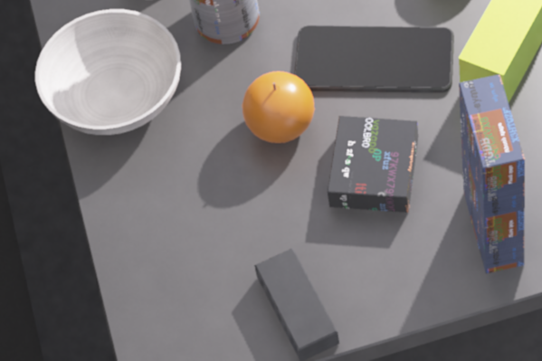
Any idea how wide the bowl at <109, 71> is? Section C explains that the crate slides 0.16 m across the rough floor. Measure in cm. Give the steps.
Depth ≈ 195.3 cm
Edges: (36, 71), (179, 71)
Size in the image = 179 − 36 = 143 px
Focal length ≈ 2040 px
Real size = depth × size in the image ÷ focal length = 195.3 × 143 ÷ 2040 = 13.7 cm
